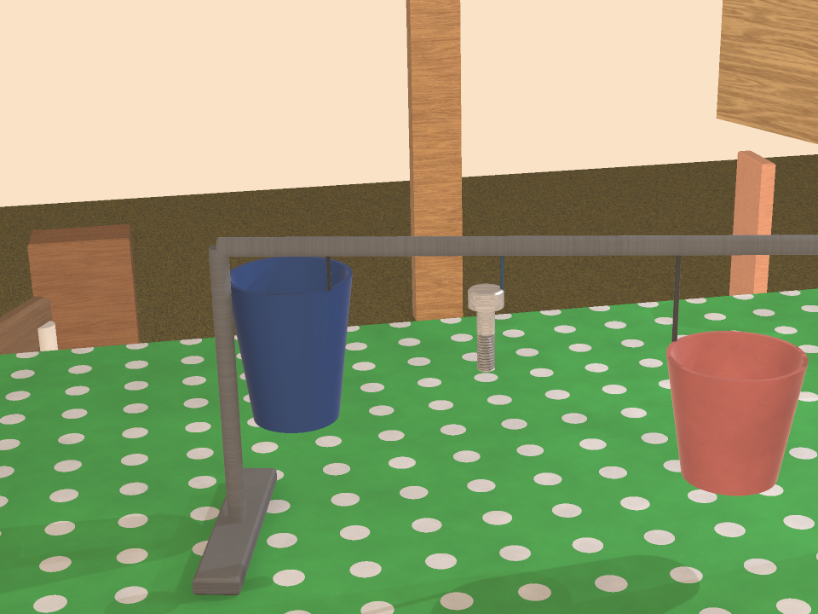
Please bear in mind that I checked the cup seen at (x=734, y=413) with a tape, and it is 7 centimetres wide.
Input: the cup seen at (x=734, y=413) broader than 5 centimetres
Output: yes
